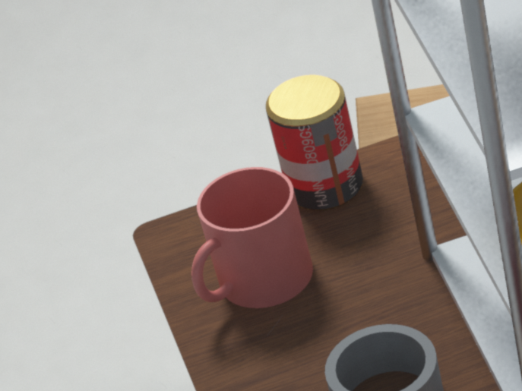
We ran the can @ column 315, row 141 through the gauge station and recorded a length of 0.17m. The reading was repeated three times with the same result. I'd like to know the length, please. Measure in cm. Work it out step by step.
True size ≈ 17.0 cm (as stated)
So the length is 17.0 cm.
